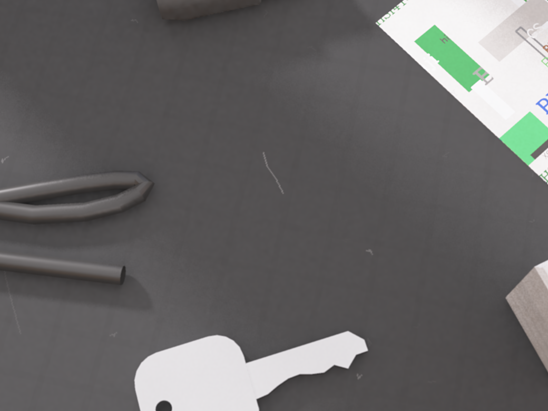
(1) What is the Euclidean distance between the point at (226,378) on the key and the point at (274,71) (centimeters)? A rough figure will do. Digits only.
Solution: 8
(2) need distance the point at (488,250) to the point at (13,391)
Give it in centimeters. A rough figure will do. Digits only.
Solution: 12
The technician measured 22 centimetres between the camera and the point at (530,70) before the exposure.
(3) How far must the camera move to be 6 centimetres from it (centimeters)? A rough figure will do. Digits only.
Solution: 16
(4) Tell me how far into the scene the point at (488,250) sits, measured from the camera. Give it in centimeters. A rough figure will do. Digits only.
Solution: 20
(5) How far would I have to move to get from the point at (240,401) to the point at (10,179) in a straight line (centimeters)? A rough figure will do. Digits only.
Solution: 8
